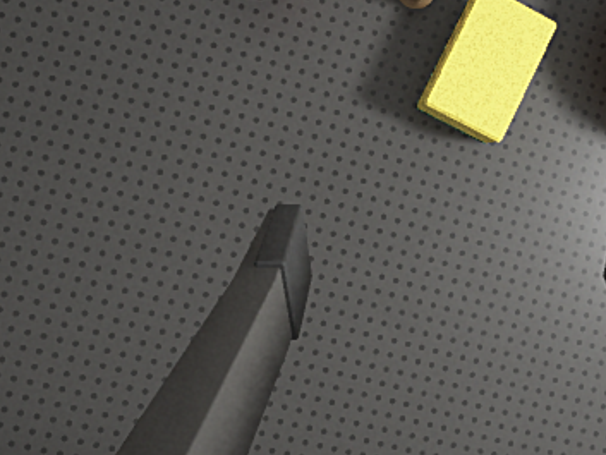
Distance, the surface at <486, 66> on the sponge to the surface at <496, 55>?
About 1 cm
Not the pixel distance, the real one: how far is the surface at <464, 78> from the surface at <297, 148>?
About 12.1 cm
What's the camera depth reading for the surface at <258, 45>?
About 36.8 cm
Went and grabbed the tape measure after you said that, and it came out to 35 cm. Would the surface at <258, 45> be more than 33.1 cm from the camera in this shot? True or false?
True
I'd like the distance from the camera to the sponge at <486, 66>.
About 31.1 cm
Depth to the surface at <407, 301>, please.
About 36.4 cm
